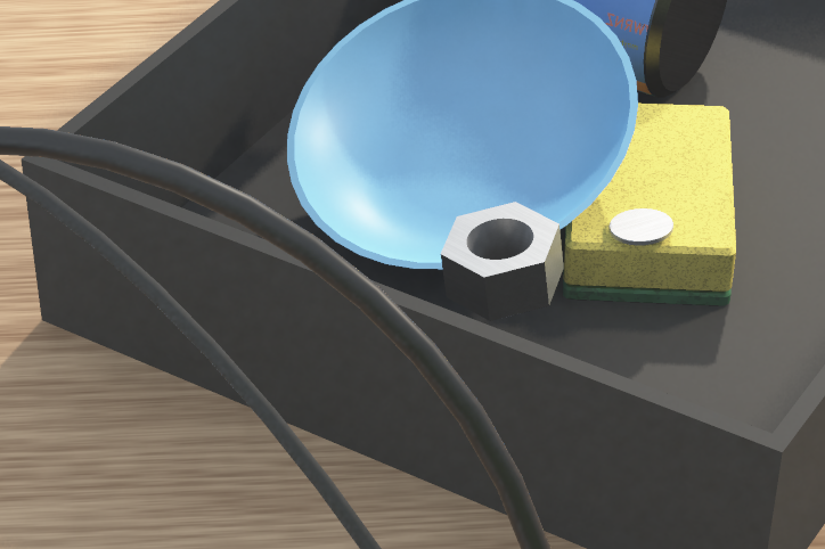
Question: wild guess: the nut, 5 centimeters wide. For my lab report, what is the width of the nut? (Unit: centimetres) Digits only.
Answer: 4

